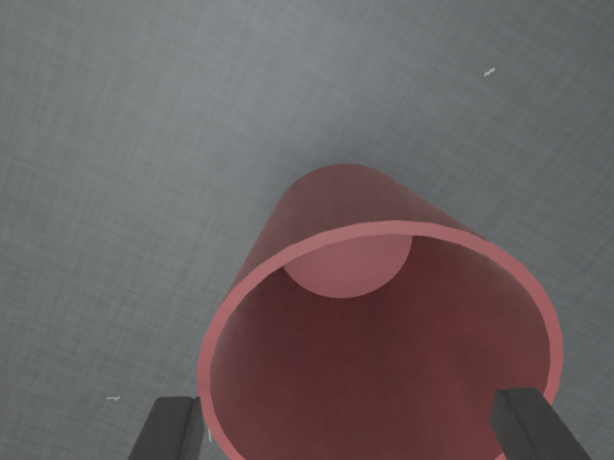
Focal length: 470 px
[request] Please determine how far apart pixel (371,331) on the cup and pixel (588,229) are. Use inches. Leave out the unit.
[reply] 4
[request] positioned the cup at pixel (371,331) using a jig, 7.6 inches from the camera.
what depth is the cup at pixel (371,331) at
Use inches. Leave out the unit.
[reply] 7.6
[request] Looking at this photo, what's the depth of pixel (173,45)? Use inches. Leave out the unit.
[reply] 6.8
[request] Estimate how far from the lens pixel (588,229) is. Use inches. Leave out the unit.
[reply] 8.2
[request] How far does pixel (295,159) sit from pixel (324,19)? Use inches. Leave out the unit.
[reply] 2.1
